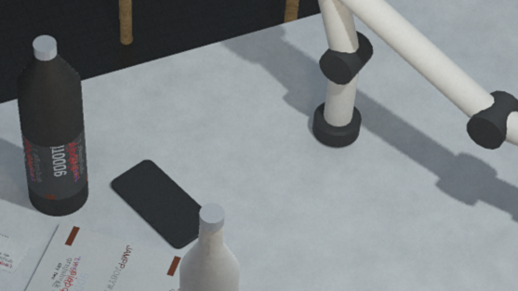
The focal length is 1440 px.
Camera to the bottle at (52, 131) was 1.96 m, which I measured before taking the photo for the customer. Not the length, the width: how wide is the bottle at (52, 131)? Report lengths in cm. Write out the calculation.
Depth = 196.0 cm (given)
Endpoints: (20, 128), (83, 123)
Span in the image = √((83 − 20)² + (128 − 123)²) = 63 px
Actual span = depth × span in the image / focal length = 196.0 × 63 / 1440 = 8.6 cm
